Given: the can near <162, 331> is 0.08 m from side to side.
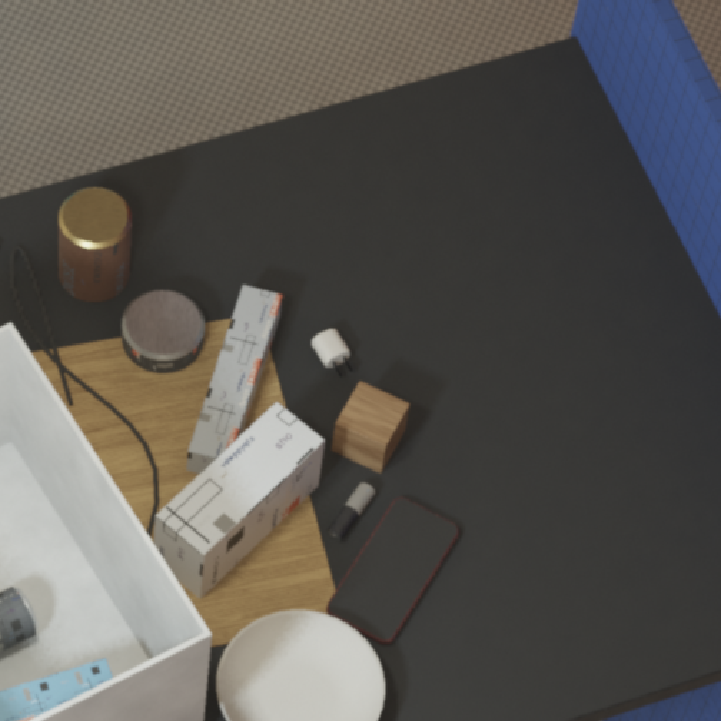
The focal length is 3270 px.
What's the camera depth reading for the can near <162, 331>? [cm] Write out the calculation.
True size = 8.0 cm, as given
Edges: (122, 331), (203, 331)
Size in pixels = 203 - 122 = 81 px
Depth = focal length * true size / size in pixels = 3270 * 8.0 / 81 = 323.0 cm
